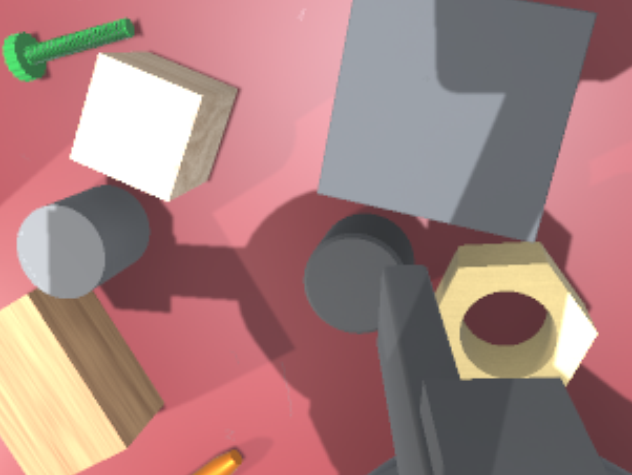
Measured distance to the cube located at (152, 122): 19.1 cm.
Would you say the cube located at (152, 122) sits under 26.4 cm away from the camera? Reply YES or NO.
YES
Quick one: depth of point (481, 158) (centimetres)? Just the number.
15.5
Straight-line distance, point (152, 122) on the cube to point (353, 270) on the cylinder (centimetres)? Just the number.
7.2
